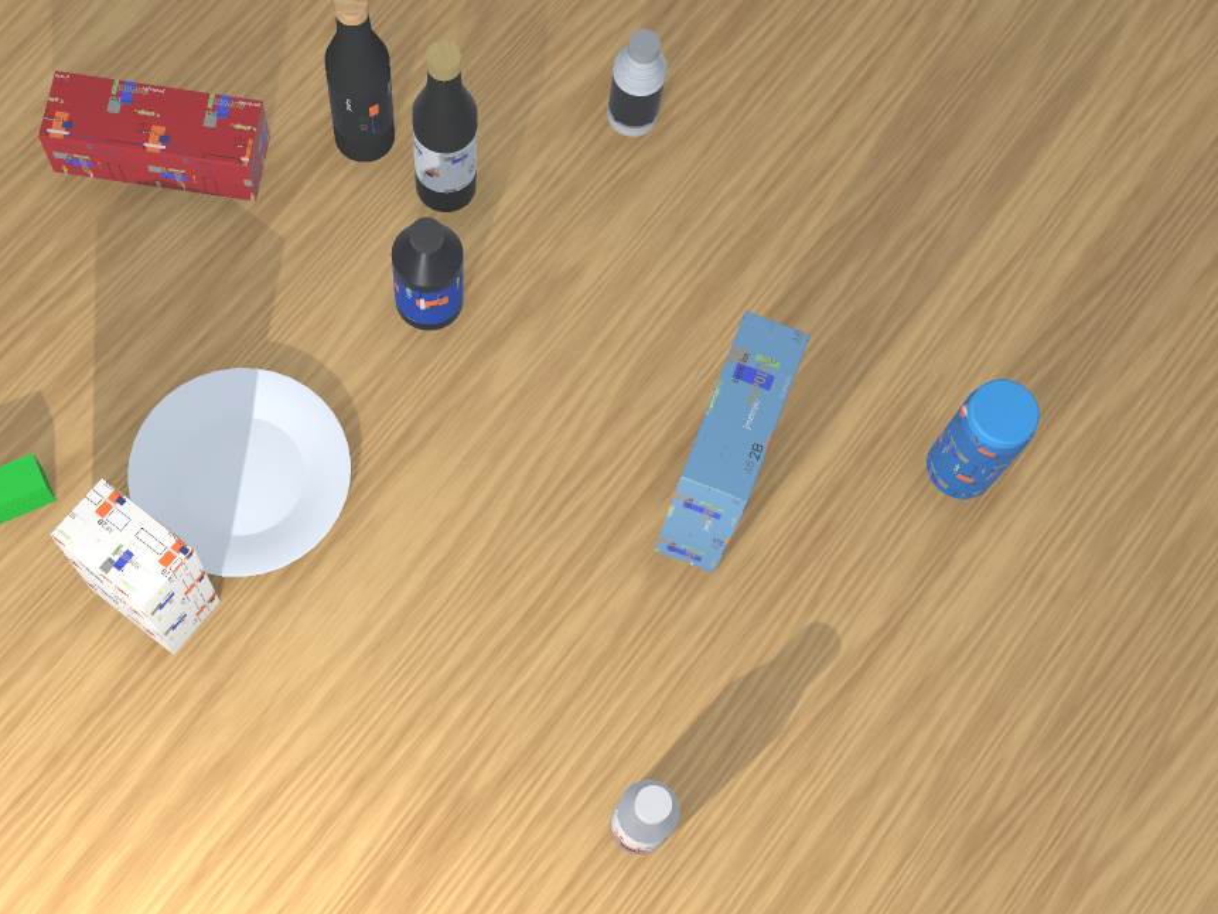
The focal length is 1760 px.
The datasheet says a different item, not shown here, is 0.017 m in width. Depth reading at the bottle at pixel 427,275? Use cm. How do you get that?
Real size: about 6.3 cm
Opposite edges: (393, 273), (463, 273)
Apparent size = 463 - 393 = 70 px
Distance from the camera = focal length * real size / apparent size = 1760 * 6.3 / 70 = 158.4 cm
